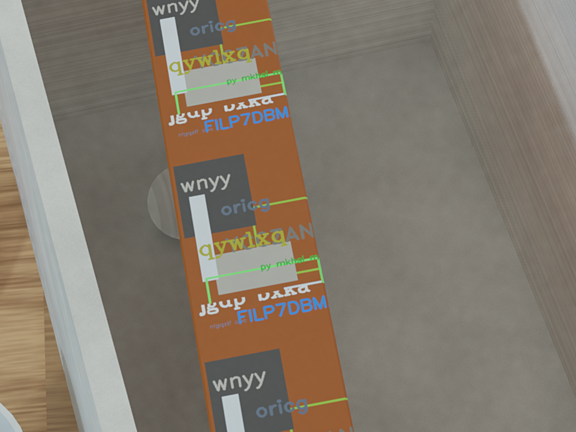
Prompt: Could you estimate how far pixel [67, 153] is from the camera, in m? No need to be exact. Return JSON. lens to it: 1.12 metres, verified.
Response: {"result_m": 1.12}

